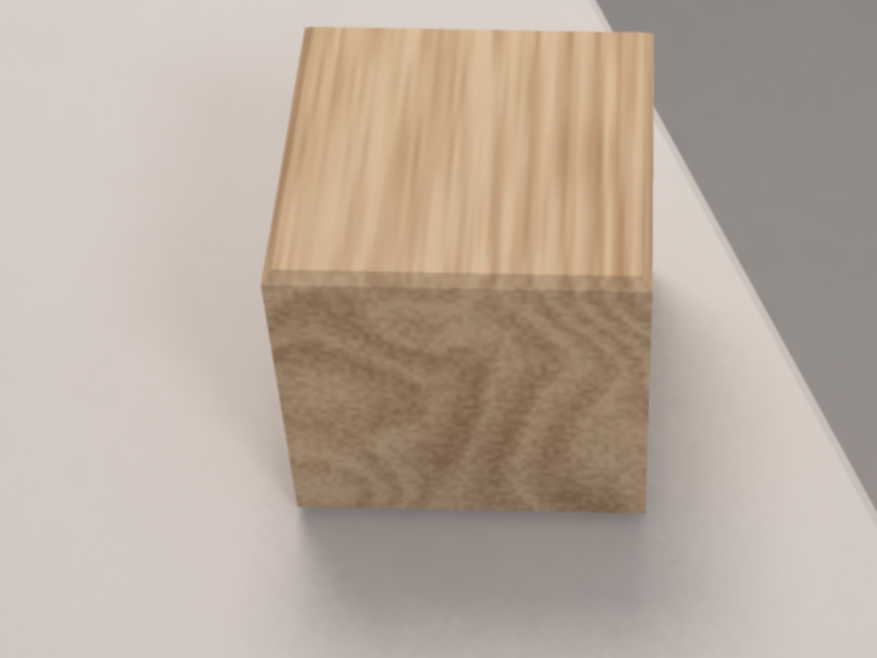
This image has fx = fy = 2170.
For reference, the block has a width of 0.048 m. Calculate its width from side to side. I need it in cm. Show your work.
Physical size = 4.8 cm (as stated)
There's nothing to calculate: the width is 4.8 cm.
